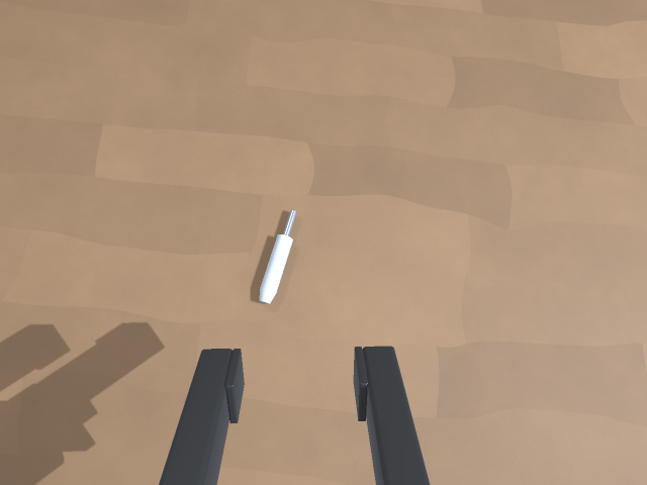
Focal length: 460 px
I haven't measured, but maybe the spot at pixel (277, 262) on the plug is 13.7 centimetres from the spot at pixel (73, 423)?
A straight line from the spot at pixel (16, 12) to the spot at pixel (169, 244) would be 19.7 centimetres long.
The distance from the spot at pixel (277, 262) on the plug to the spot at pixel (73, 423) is 13.8 centimetres.
